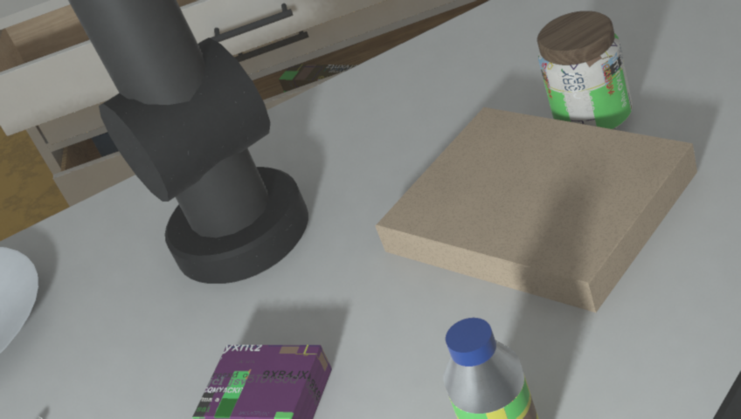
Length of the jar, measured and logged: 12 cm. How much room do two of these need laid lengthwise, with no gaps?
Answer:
24 cm
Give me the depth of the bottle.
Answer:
about 84.4 cm
